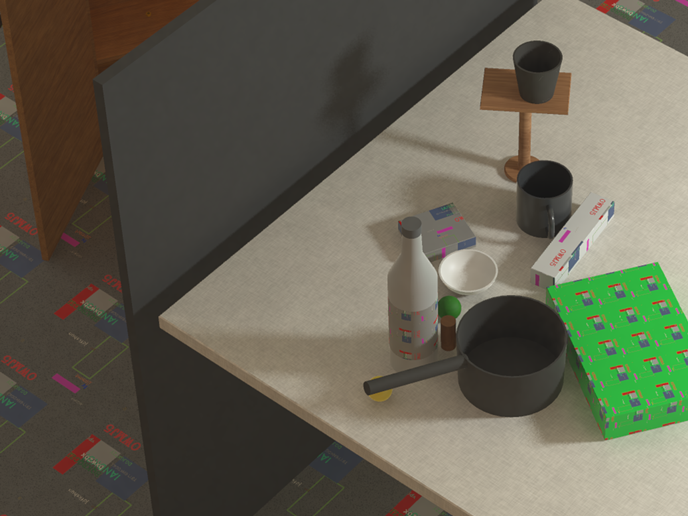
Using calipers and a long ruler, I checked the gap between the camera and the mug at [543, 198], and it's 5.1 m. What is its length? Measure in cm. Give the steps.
Distance = 510.0 cm (from the question)
Edge pixels: (542, 238), (545, 159)
Size in the image = sqrt((545 - 542)^2 + (238 - 159)^2) = 79 px
Focal length: about 2550 px
Real size = distance * size in the image / focal length = 510.0 * 79 / 2550 = 15.8 cm
